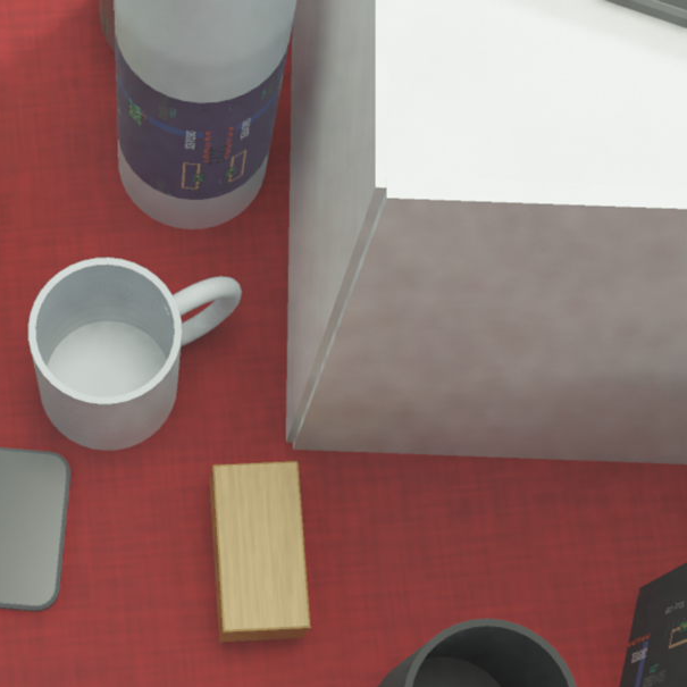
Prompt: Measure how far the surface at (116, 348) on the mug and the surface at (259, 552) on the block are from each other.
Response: about 13.1 cm

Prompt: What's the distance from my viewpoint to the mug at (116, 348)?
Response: about 84.5 cm

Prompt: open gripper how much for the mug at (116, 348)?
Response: about 7.2 cm

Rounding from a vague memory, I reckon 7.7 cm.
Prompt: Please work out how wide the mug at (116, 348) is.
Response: about 7.2 cm

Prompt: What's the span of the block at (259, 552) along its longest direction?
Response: about 8 cm

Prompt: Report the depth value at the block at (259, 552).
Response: about 78.2 cm

